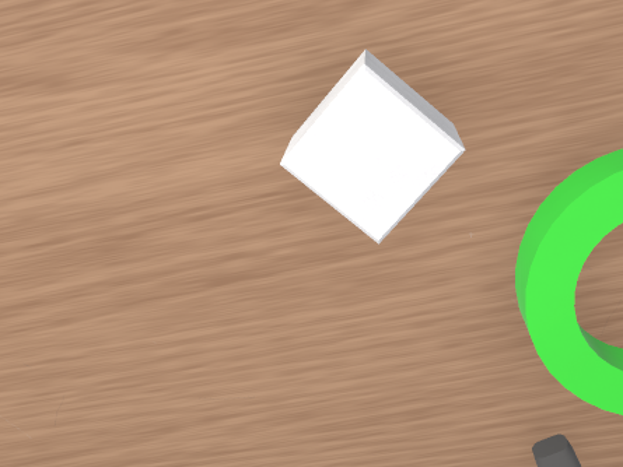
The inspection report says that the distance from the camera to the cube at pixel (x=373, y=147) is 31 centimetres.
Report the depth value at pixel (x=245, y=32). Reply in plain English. It's 35.1 centimetres away.
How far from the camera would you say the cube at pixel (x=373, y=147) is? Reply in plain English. The depth is 31 centimetres.
